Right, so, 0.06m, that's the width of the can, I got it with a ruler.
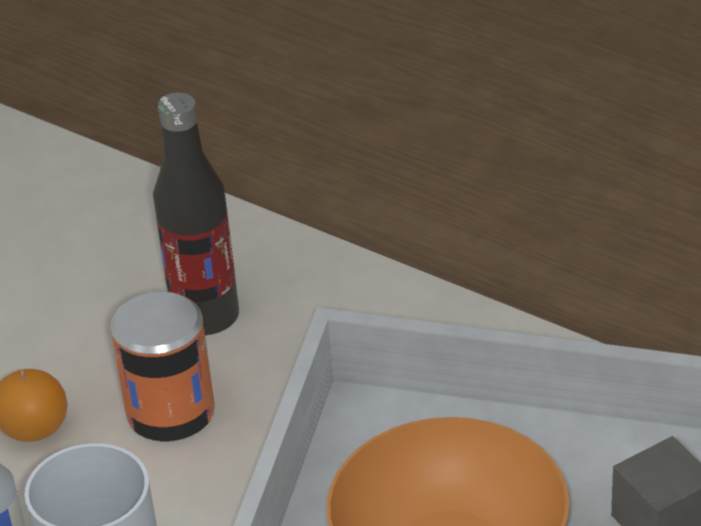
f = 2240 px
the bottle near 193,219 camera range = 1.56m.
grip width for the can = 0.06m.
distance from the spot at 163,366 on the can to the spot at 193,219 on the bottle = 0.12m.
